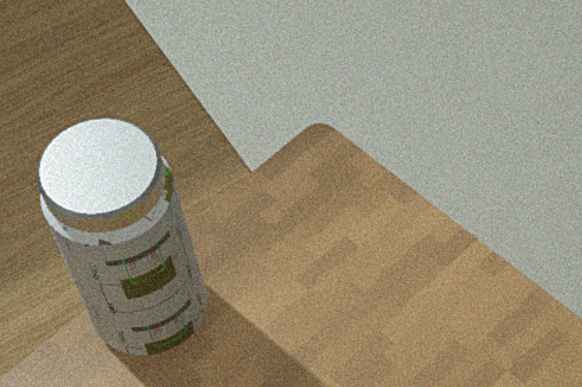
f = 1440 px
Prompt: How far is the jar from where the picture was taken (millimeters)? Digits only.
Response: 674

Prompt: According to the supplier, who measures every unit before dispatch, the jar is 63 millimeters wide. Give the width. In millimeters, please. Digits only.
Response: 63

